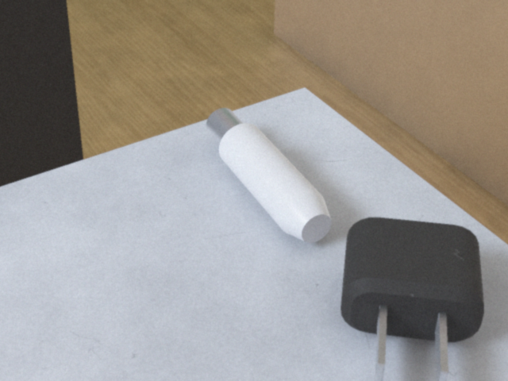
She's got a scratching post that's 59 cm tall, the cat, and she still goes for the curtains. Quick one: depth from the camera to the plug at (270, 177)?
24.6 cm
